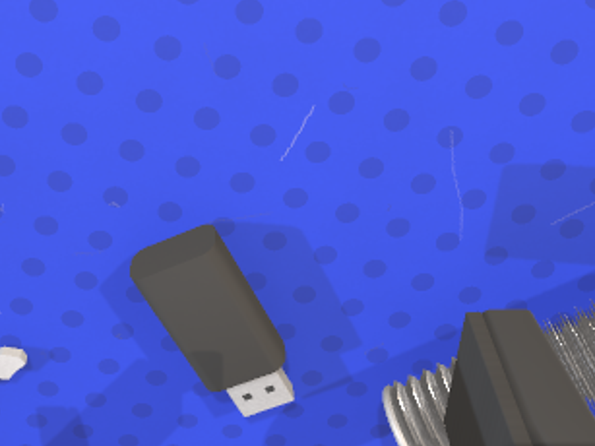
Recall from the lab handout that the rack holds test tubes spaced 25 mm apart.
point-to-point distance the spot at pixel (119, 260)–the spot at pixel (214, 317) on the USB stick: 22 mm.
